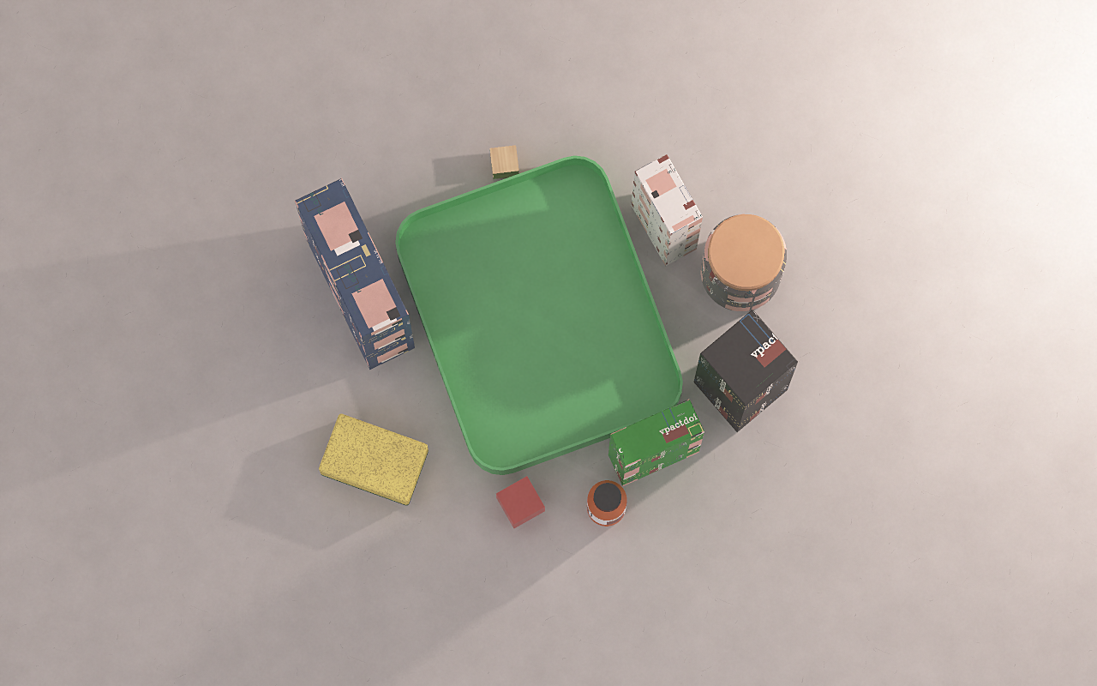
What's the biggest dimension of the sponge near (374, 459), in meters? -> 0.1
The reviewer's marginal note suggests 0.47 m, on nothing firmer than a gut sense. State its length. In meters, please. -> 0.1
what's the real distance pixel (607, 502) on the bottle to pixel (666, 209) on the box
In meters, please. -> 0.32
